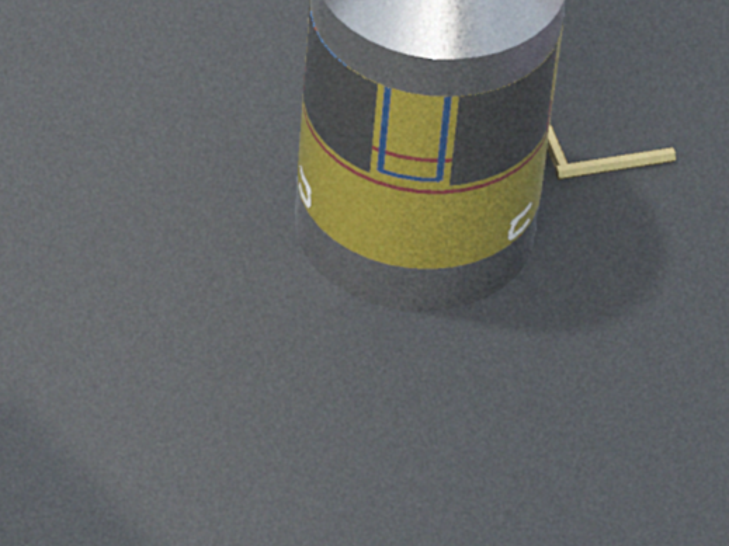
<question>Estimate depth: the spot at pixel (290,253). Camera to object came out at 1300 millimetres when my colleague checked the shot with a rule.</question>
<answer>1300 millimetres.</answer>
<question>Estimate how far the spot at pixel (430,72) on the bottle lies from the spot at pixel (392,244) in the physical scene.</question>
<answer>About 71 millimetres.</answer>
